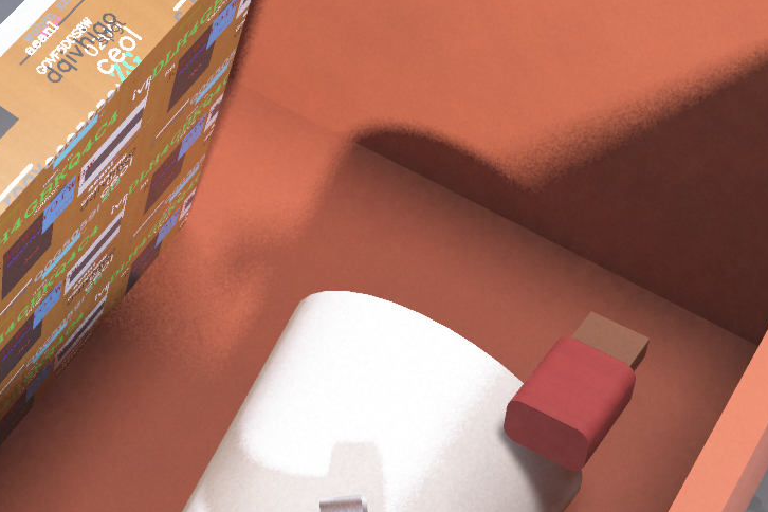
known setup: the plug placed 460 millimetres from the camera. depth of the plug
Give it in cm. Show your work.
Distance from the camera = 46.0 cm, as given
There's nothing to calculate: the depth is 46.0 cm.
